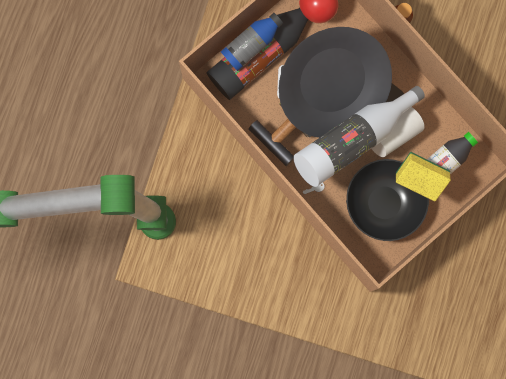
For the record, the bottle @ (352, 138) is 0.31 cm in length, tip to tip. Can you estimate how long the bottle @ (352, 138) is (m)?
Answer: That 0.31 cm doesn't fit this picture. I'd estimate 0.31 metres.
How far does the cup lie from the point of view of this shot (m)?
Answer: About 2.46 metres
